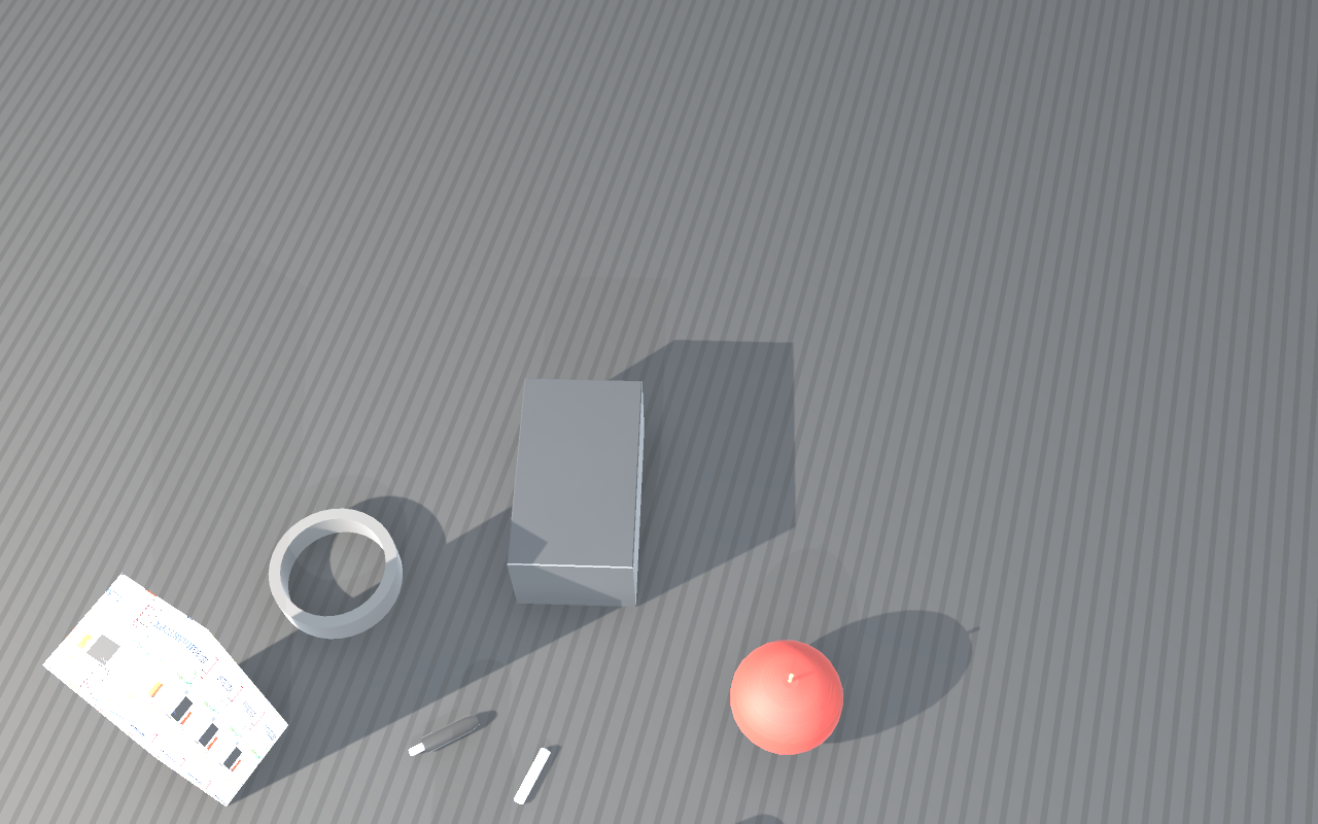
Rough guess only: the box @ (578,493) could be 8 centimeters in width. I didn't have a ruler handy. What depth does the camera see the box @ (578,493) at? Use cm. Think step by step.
Actual size ≈ 8.9 cm
Edge pixels: (514, 489), (641, 495)
Size in the image = √((641 - 514)² + (495 - 489)²) = 127 px
Focal length ≈ 1400 px
Depth = focal length · actual size / size in the image = 1400 · 8.9 / 127 = 98.1 cm
